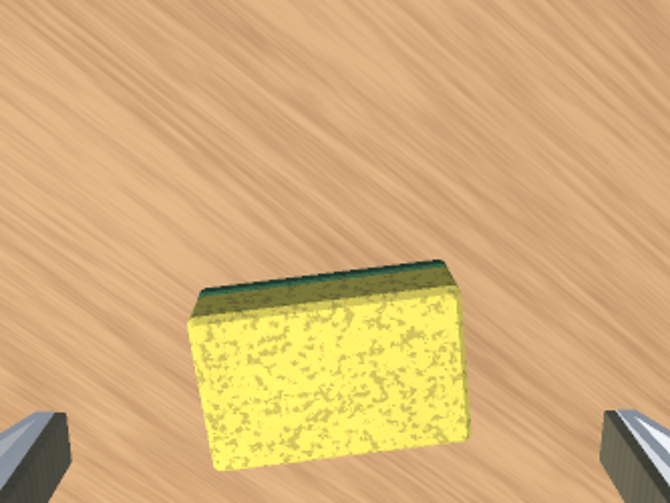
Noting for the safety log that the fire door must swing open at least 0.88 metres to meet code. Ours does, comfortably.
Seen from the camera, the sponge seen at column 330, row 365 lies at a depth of 0.21 metres.
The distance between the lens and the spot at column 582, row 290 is 0.233 metres.
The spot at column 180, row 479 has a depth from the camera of 0.254 metres.
